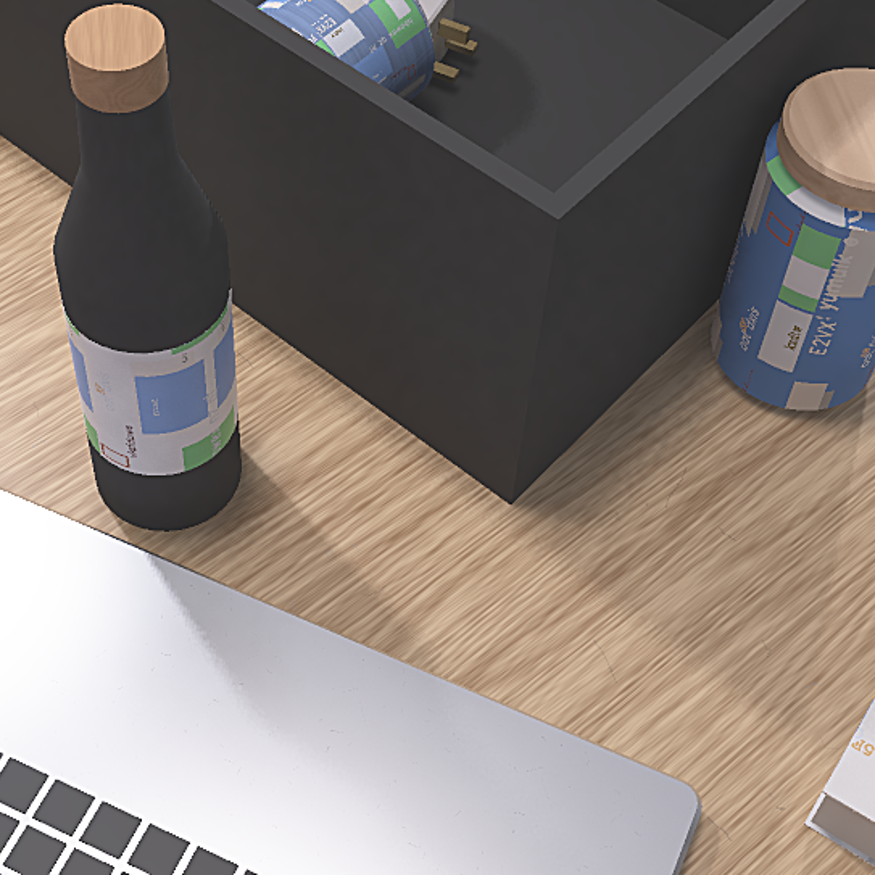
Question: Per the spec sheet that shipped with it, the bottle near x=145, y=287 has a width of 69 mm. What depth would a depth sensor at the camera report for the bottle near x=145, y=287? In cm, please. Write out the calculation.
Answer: True size = 6.9 cm (your figure)
Edge pixels: (58, 282), (228, 252)
Apparent size = sqrt((228 - 58)^2 + (282 - 252)^2) = 173 px
Focal length: about 1690 px
Distance from the camera = focal length * true size / apparent size = 1690 * 6.9 / 173 = 67.4 cm
